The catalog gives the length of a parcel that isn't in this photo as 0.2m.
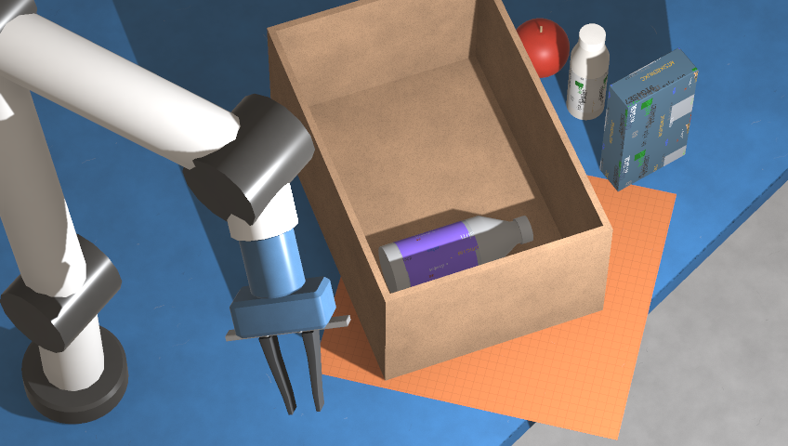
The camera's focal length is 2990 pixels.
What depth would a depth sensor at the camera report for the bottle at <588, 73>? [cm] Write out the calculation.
Real size ~ 4.2 cm
Edge pixels: (570, 69), (607, 73)
Apparent size = sqrt((607 - 570)**2 + (73 - 69)**2) = 37 px
Depth = focal length * real size / apparent size = 2990 * 4.2 / 37 = 339.4 cm
